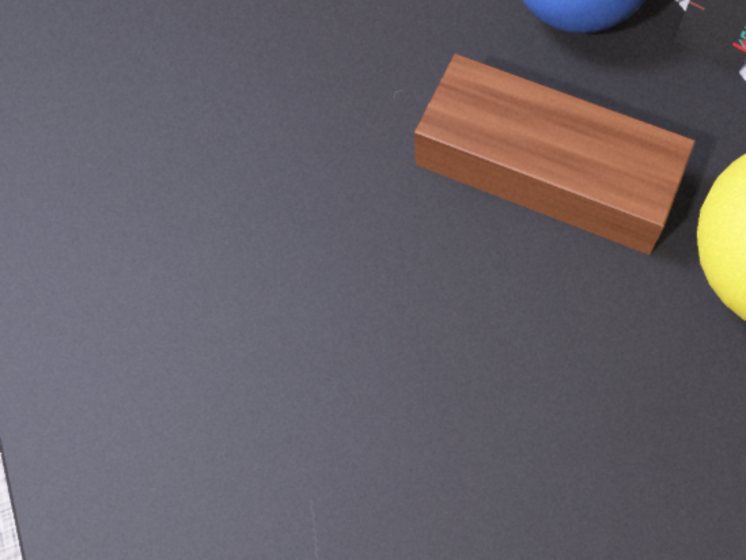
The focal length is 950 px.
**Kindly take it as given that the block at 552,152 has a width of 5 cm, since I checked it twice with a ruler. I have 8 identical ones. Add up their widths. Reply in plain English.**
Going by the figure you gave, it's 40 cm.

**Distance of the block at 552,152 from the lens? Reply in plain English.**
The depth is 39.3 cm.

